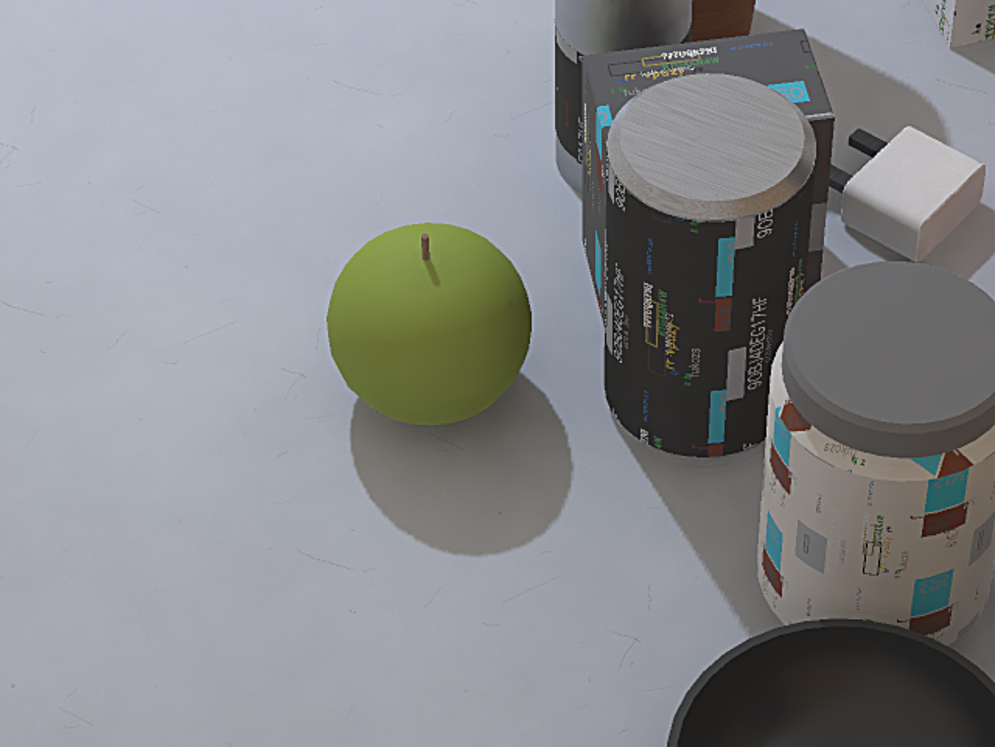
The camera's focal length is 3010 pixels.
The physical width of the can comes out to 6.5 cm.
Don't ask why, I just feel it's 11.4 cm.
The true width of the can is 6.5 cm.
